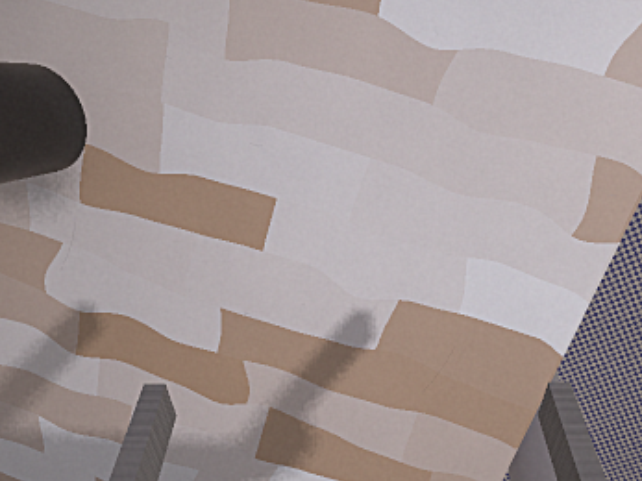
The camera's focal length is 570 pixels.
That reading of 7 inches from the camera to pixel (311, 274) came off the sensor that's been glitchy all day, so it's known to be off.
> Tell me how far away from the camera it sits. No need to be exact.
Depth: 9 inches.
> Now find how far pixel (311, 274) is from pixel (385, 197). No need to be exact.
I get 2 inches.
